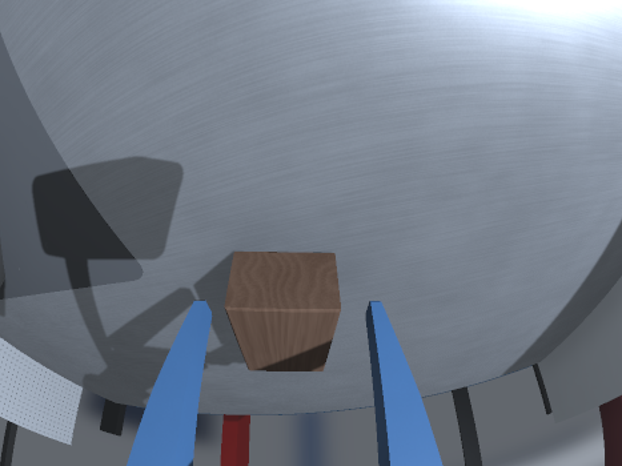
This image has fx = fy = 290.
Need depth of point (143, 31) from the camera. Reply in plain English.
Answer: Depth: 6.3 cm.
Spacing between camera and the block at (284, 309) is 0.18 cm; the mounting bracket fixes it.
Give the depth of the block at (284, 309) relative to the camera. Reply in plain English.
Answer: It looks closer to 11.1 cm, so I'd double-check that 0.18 cm.
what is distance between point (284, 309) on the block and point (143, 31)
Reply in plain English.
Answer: It's about 11.3 cm.
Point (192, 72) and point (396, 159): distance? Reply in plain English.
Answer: roughly 7.7 cm
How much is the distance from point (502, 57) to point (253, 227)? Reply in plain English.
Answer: Just about 12 cm.
